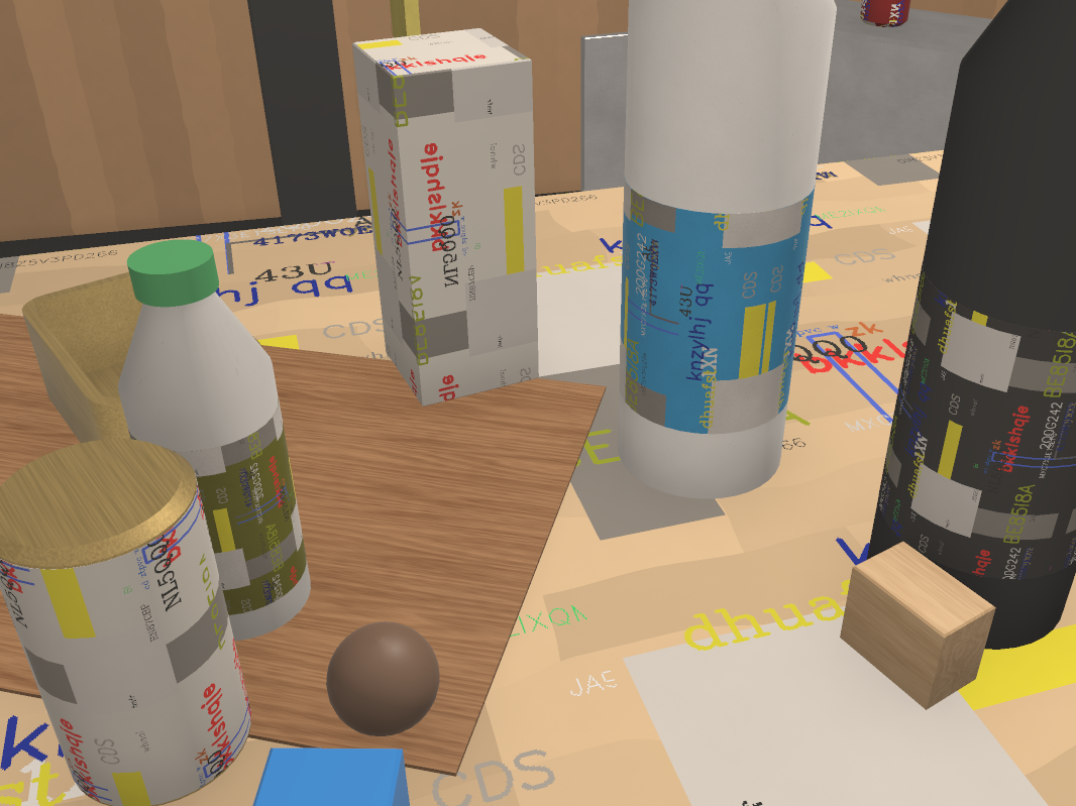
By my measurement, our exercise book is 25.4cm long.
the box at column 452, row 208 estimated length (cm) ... 19.7
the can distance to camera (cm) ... 34.5
